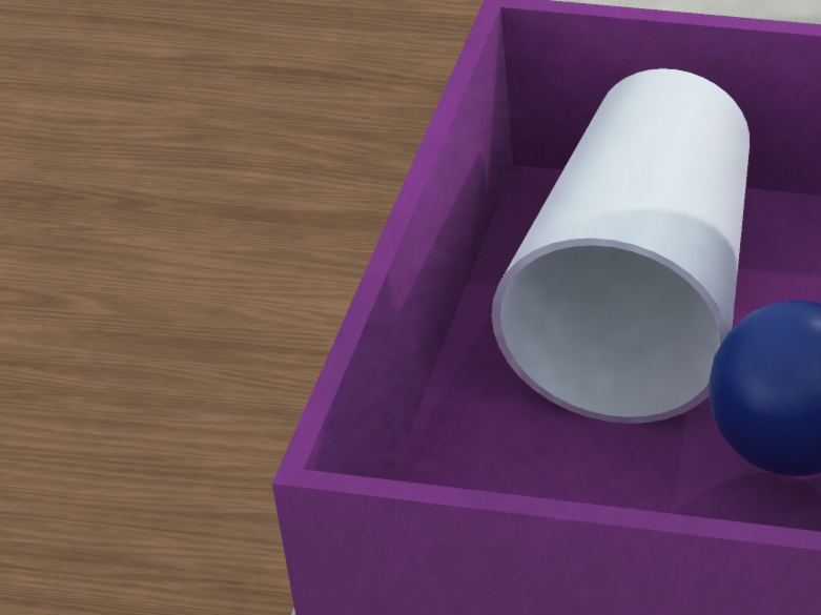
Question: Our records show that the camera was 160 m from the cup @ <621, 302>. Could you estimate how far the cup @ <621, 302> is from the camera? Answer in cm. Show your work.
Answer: 160 m can't be right, so I'll go by the picture.
Physical span ≈ 6.8 cm
Edges: (541, 211), (736, 278)
Apparent span = √((736 - 541)² + (278 - 211)²) = 206 px
Focal length ≈ 2500 px
Distance = focal length × physical span / apparent span = 2500 × 6.8 / 206 = 82.5 cm
